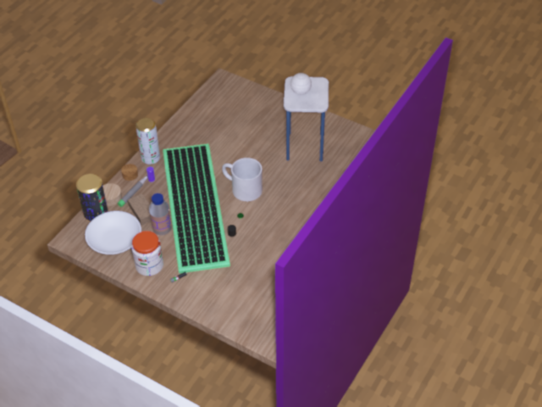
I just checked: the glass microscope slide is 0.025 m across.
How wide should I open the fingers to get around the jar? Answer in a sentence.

The width of the jar is 0.07 m.

